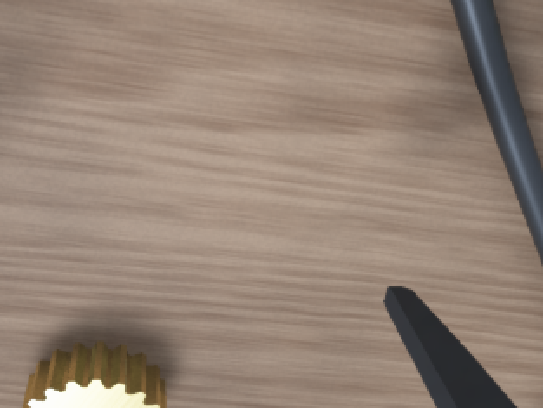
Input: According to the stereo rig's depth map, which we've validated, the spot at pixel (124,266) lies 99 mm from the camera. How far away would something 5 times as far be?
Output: 495 mm
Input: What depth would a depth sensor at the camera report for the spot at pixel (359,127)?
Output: 92 mm
